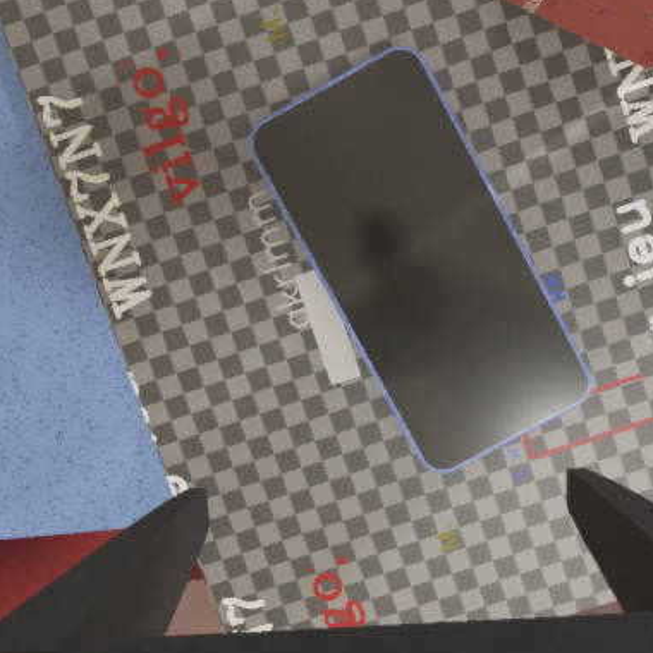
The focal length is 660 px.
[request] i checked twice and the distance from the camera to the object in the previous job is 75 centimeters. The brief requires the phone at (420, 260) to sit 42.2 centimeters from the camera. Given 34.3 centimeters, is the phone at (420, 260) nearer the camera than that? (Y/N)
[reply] Y.
